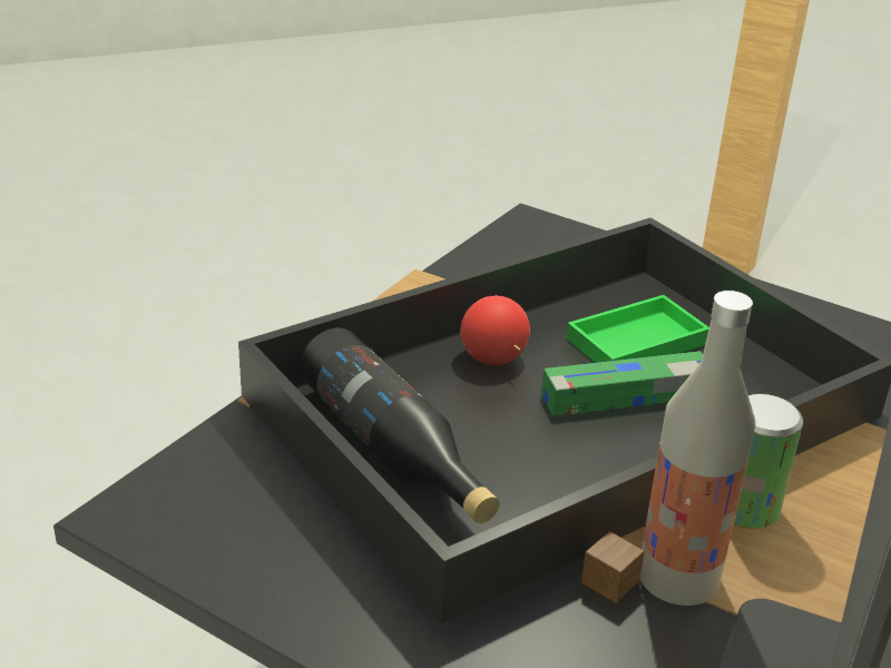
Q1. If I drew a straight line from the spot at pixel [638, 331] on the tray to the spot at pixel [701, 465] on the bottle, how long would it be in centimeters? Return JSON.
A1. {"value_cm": 48.8}

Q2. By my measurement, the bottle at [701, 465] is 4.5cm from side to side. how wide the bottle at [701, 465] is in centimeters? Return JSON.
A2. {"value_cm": 4.5}

